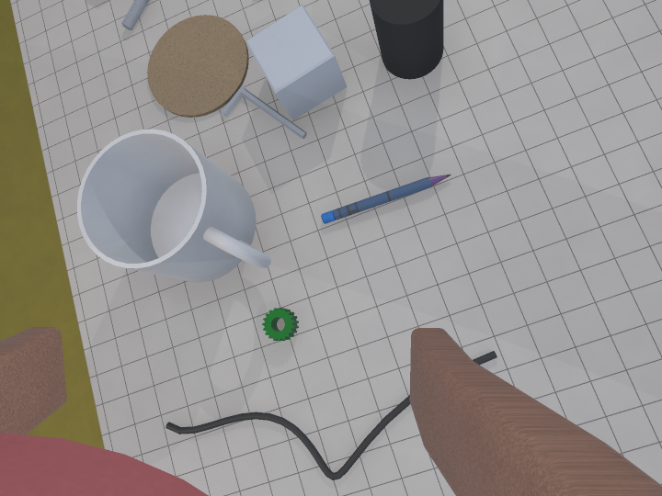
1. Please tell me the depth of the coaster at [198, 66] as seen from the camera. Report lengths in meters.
Around 0.43 m.
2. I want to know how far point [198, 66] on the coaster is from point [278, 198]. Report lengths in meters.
Around 0.138 m.
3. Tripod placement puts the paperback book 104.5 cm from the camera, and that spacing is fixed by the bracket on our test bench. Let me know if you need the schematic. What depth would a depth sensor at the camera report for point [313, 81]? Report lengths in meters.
Around 0.371 m.
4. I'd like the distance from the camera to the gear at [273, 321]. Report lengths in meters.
Around 0.373 m.
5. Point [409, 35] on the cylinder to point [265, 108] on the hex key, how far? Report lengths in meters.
Around 0.131 m.
